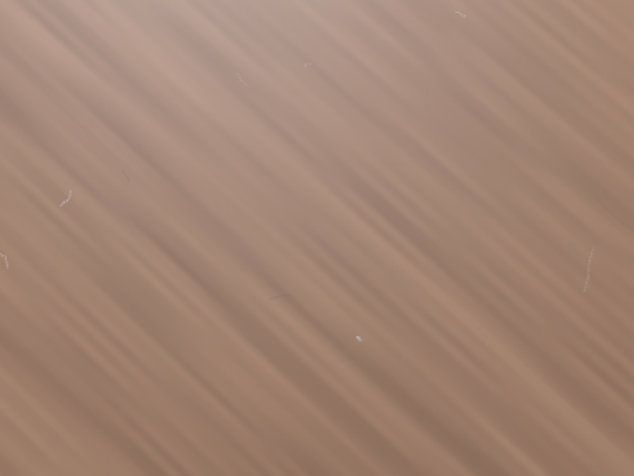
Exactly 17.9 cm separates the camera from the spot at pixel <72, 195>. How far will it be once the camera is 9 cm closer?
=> 8.9 cm
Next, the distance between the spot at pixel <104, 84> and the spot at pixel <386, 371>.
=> approximately 9.9 cm
